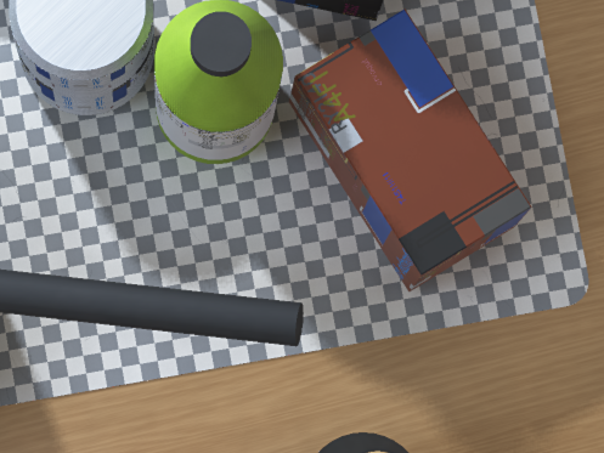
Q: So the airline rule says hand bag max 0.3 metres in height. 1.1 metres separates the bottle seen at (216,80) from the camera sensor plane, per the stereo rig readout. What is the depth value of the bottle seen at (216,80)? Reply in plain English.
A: 1.1 metres.
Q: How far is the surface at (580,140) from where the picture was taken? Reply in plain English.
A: That's 1.2 metres.
